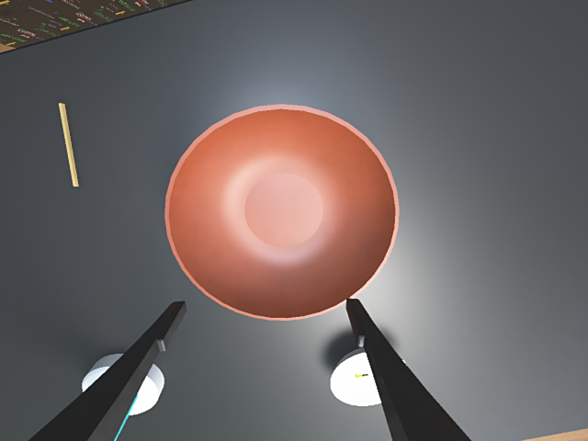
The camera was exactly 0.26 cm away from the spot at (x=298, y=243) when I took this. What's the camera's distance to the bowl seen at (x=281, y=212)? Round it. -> 0.24m
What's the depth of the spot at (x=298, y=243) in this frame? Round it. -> About 0.26m, going by the photo. Is 0.26 cm a typo?
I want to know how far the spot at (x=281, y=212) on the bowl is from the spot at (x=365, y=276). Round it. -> 0.1m
